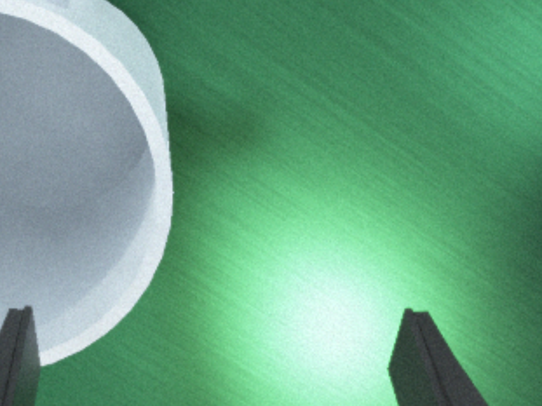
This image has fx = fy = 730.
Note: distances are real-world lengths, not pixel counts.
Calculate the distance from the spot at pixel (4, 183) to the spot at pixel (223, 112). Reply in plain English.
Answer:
About 7.7 centimeters.
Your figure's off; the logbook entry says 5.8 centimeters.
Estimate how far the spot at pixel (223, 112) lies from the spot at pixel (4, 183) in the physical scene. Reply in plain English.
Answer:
The stated value is 5.8 centimeters.
